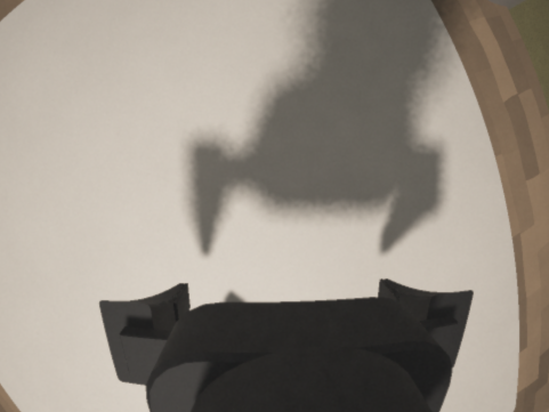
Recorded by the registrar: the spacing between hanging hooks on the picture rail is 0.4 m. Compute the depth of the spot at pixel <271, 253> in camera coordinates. 0.17 m
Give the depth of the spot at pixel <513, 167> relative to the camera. 0.17 m
